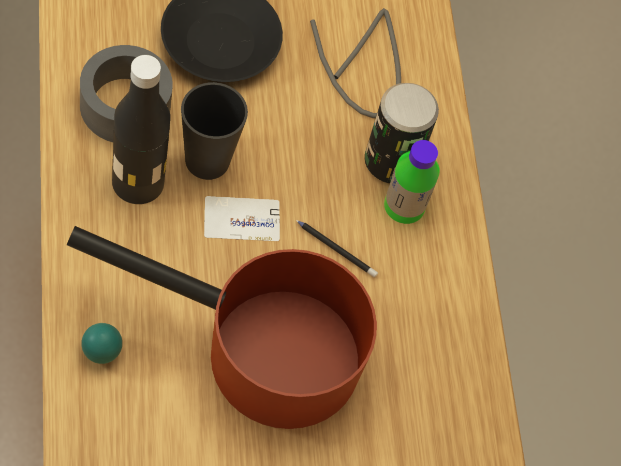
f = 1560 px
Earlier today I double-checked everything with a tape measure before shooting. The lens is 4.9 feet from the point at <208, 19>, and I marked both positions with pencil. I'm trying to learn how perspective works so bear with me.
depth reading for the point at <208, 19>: 4.9 feet
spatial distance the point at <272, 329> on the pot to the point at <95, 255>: 0.6 feet
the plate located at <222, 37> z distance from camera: 4.9 feet
